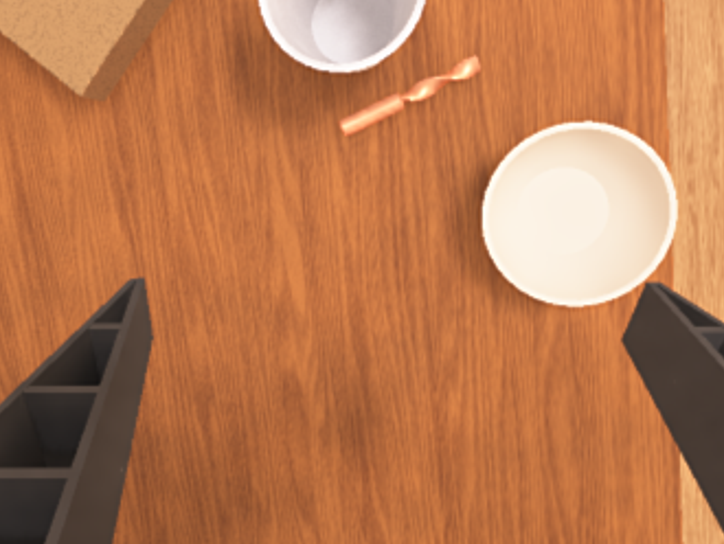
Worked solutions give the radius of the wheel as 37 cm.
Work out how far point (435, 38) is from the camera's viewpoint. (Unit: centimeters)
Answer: 36
